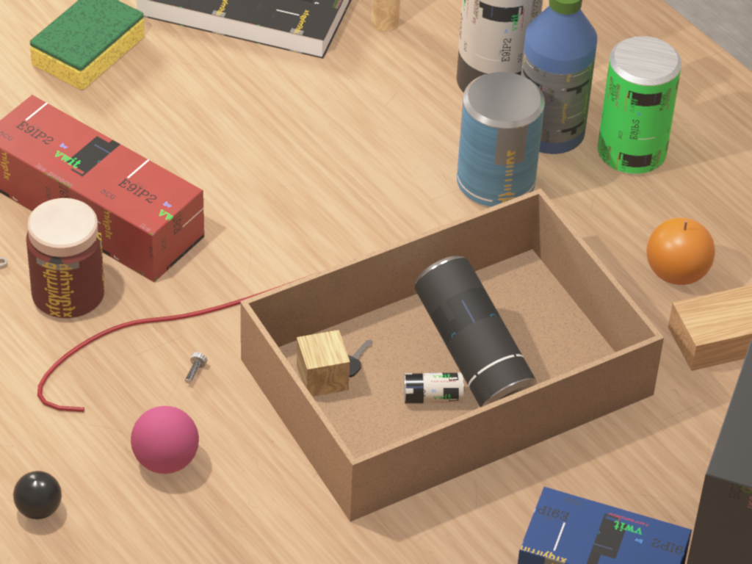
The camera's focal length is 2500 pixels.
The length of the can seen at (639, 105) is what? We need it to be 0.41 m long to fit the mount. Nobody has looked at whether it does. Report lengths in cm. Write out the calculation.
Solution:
Distance from the camera ≈ 232.3 cm
Opposite edges: (629, 173), (649, 36)
Size in pixels = sqrt((649 - 629)^2 + (173 - 36)^2) = 138 px
Actual size = distance from the camera * size in pixels / focal length = 232.3 * 138 / 2500 = 12.8 cm
